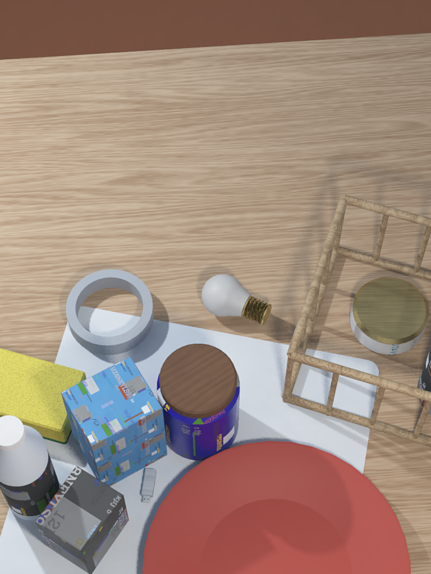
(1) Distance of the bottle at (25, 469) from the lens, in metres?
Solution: 1.072 m
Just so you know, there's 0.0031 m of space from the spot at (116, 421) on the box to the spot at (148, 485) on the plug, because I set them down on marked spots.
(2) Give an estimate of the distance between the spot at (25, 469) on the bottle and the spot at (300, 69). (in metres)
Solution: 0.674 m
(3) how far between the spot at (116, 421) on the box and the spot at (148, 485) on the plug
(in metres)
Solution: About 0.124 m, going by the photo. Is 0.0031 m a typo?
